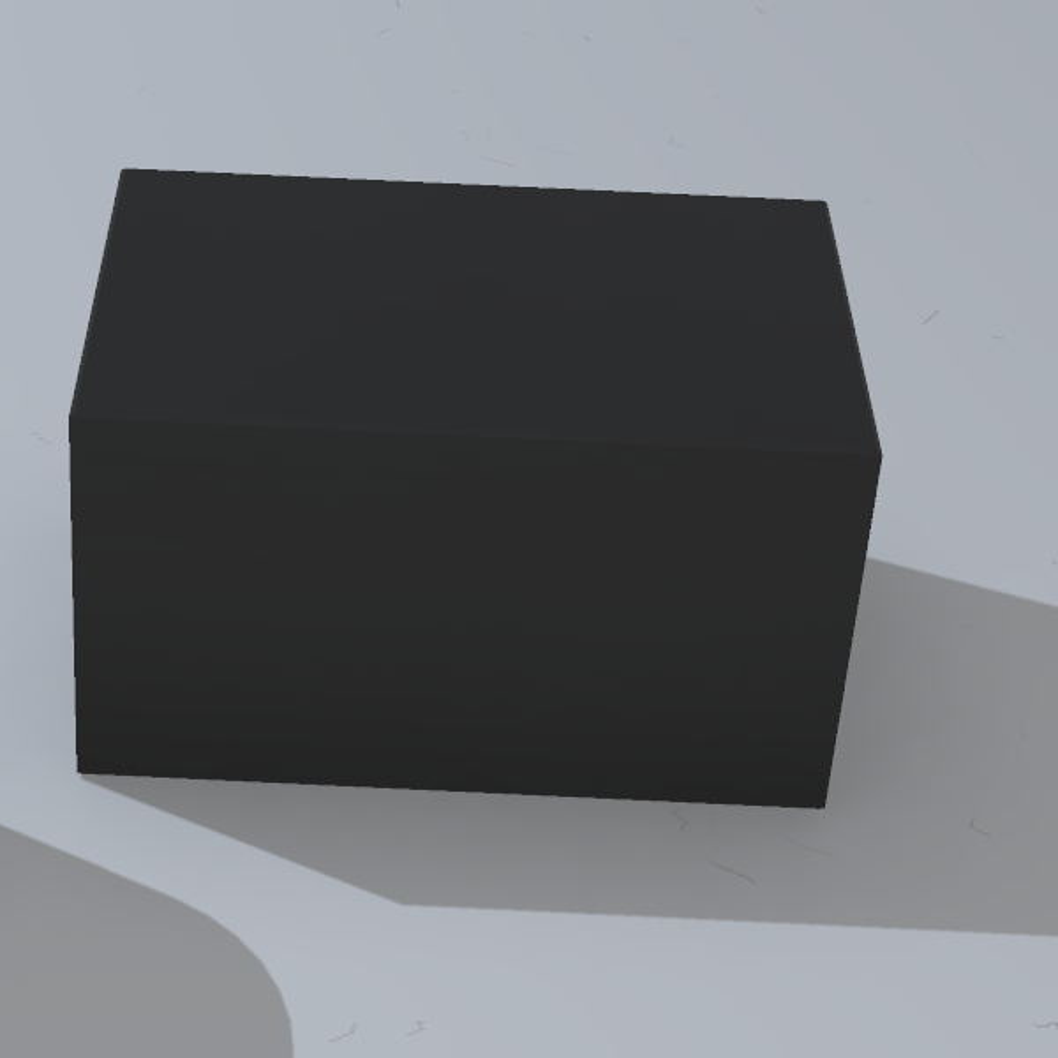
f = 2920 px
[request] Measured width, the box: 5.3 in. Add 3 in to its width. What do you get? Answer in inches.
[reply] It works out to 8.3 in.
